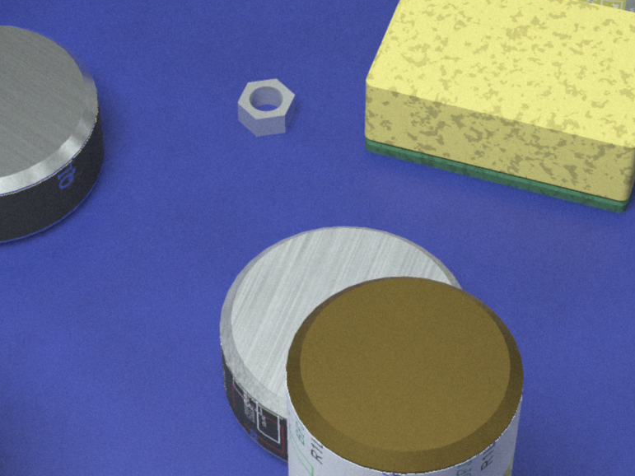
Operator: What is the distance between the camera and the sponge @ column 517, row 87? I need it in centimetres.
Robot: 72 cm
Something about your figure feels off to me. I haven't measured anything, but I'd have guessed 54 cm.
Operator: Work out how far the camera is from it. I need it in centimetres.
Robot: 72 cm
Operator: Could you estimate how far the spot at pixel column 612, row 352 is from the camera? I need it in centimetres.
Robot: 70 cm
